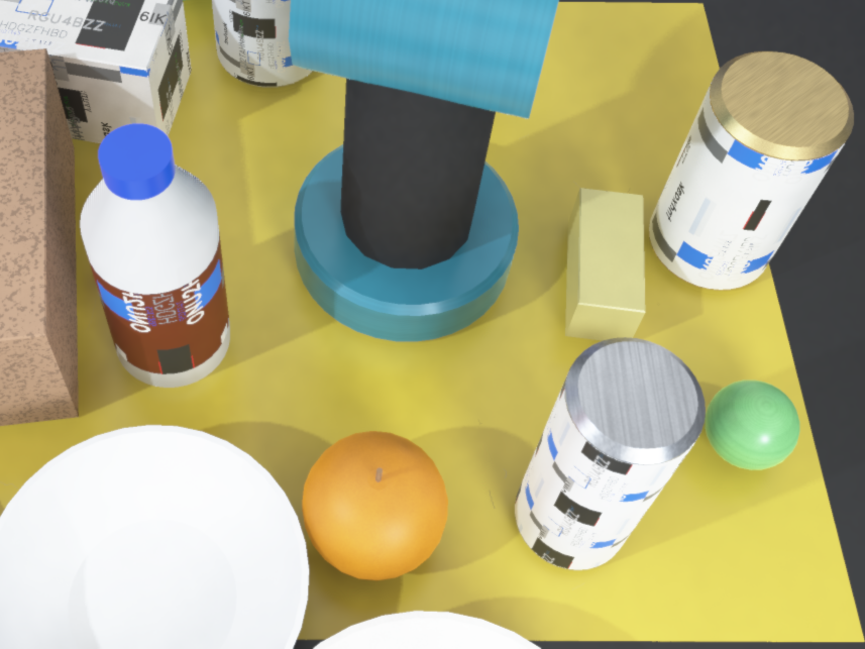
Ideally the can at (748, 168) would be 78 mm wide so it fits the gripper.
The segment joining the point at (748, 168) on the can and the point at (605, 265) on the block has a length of 89 mm.
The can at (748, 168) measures 65 mm across.
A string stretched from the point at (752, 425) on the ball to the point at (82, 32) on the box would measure 392 mm.
